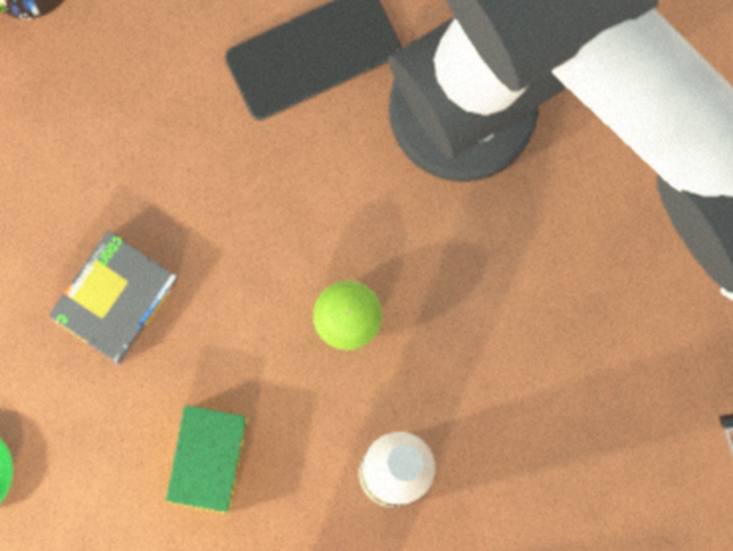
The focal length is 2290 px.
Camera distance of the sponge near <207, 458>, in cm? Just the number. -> 205
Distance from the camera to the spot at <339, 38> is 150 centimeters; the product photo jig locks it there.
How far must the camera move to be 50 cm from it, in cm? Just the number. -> 100
